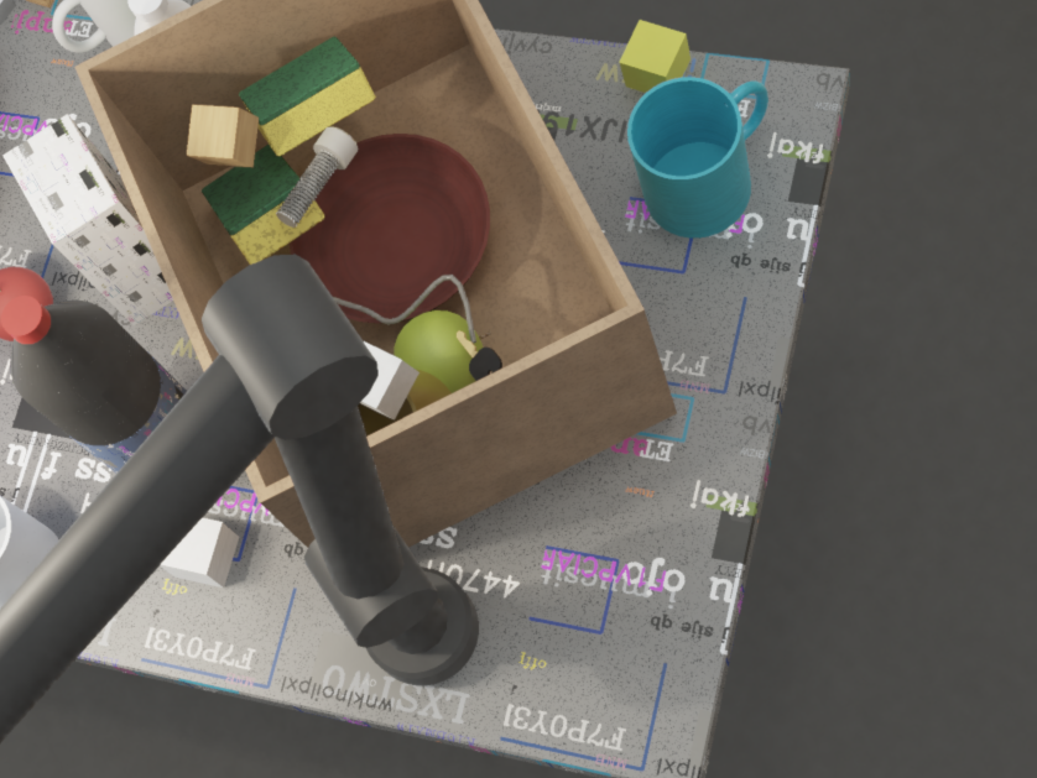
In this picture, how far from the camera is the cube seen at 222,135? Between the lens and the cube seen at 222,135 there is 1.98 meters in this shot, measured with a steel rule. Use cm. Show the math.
Distance from the camera = 198.0 cm, as given
Answer: 198.0 cm
